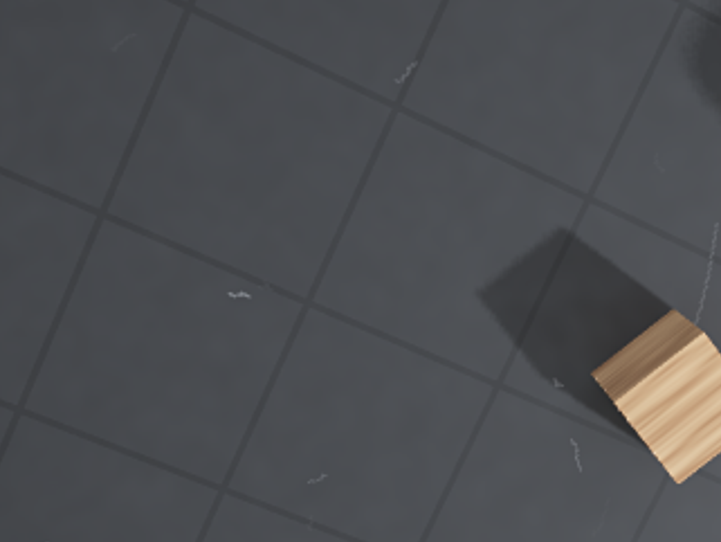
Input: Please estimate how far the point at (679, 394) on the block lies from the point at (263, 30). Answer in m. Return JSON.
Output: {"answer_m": 0.145}
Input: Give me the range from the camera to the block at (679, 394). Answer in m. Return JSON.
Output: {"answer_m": 0.336}
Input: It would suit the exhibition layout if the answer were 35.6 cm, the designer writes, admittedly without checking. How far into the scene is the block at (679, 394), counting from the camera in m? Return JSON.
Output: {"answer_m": 0.336}
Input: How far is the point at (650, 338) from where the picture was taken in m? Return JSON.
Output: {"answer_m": 0.356}
